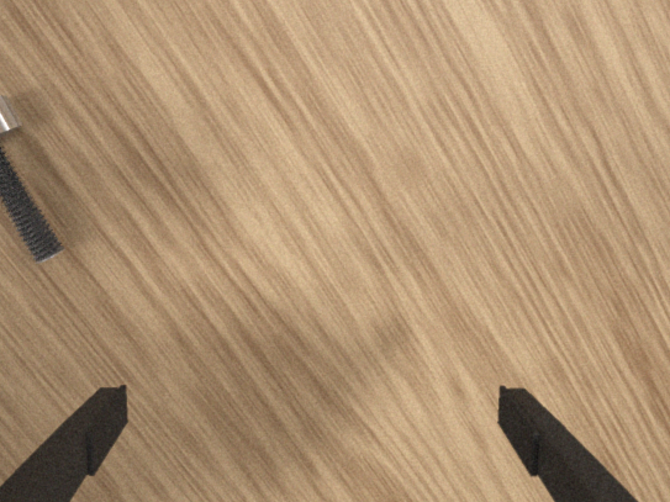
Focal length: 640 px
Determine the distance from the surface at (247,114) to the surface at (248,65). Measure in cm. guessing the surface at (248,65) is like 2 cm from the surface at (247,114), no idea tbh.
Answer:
Close to 1.7 cm.
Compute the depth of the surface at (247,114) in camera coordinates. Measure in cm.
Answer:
Roughly 22.9 cm.
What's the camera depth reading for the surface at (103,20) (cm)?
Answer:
Depth: 21.7 cm.
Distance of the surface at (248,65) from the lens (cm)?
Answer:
Close to 22.3 cm.
